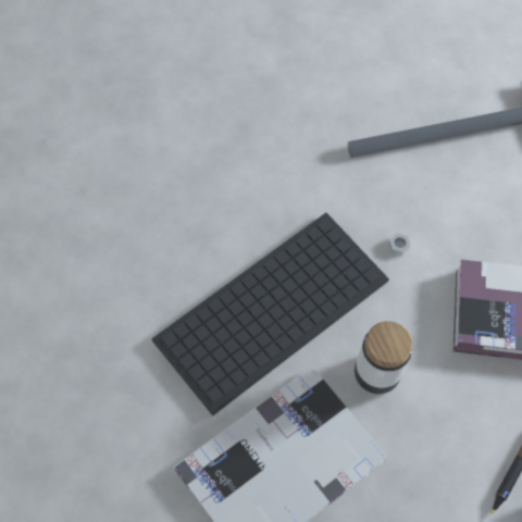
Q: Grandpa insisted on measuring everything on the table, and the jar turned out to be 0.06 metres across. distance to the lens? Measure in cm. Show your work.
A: Physical span ≈ 6.0 cm (as stated)
Endpoints: (361, 347), (405, 367)
Apparent span = √((405 − 361)² + (367 − 347)²) = 48 px
Focal length ≈ 1010 px
Depth = focal length × physical span ÷ apparent span = 1010 × 6.0 ÷ 48 = 126.2 cm
